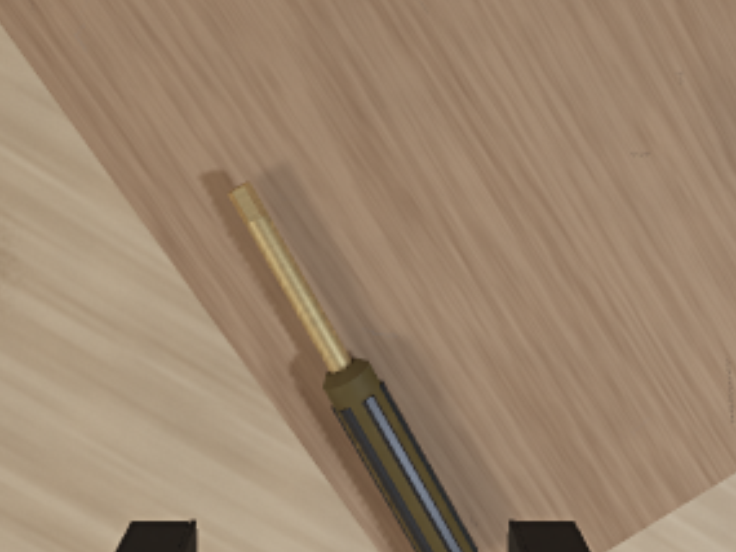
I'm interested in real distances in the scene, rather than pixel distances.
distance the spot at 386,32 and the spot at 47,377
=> 141 millimetres
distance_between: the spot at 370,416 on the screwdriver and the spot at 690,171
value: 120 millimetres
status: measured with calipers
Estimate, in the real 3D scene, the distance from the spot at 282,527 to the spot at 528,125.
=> 146 millimetres
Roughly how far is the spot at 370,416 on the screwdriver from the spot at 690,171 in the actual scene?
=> 120 millimetres
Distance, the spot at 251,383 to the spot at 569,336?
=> 99 millimetres
